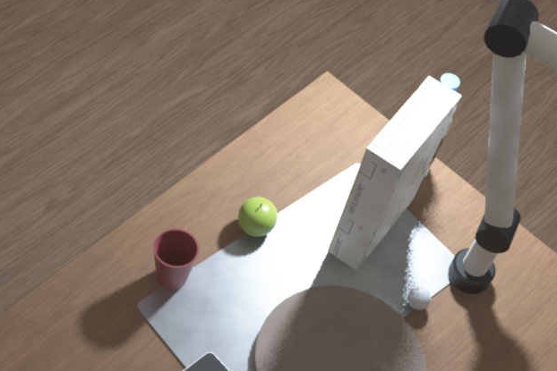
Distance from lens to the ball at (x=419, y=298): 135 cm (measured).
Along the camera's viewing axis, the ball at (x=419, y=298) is 135 cm out.
